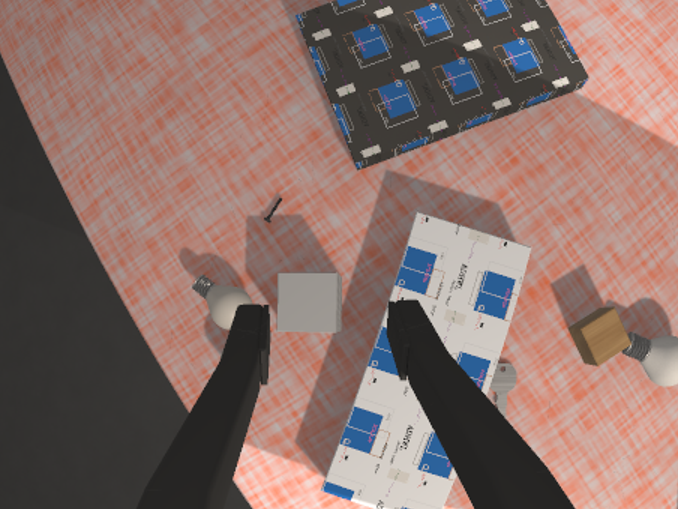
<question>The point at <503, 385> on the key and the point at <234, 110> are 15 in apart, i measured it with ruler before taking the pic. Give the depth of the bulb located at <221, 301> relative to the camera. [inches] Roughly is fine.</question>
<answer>19</answer>
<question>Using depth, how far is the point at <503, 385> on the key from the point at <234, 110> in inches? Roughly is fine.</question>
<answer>15</answer>
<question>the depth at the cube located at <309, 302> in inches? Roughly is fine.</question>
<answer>18</answer>
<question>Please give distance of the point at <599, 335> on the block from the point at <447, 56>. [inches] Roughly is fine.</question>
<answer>12</answer>
